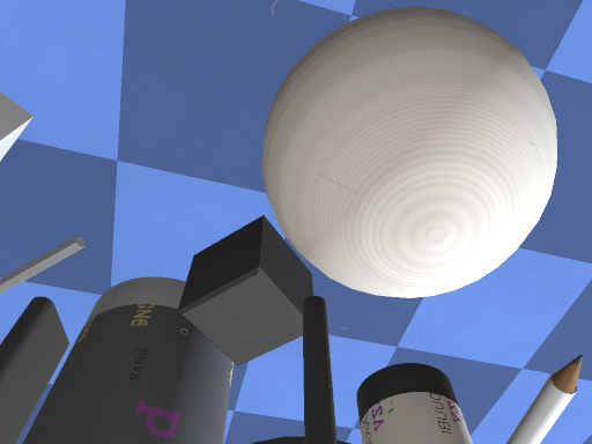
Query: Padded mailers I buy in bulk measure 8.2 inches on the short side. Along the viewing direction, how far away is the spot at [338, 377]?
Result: Its depth is about 8.1 inches.
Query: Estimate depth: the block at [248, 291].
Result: Approximately 5.4 inches.
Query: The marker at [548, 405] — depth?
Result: 8 inches or so.
